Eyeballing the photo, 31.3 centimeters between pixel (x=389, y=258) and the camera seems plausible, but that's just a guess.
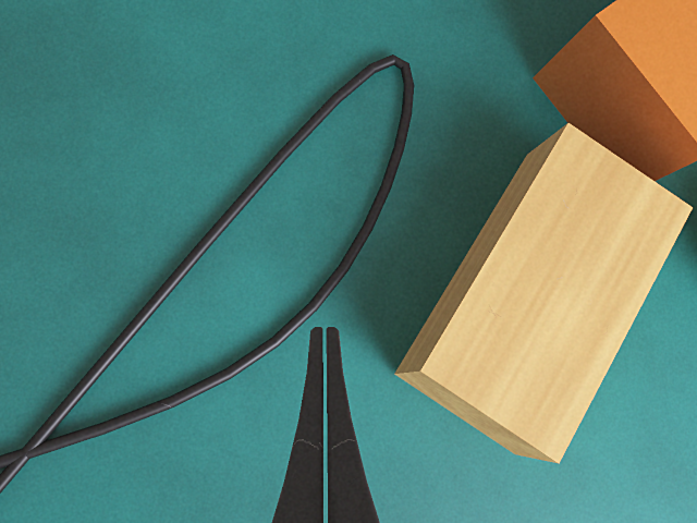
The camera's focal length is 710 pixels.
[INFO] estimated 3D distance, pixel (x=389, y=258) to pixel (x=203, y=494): 8.7 centimeters
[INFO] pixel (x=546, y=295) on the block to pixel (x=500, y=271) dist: 1.4 centimeters
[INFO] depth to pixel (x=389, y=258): 21.7 centimeters
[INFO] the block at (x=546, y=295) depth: 19.4 centimeters
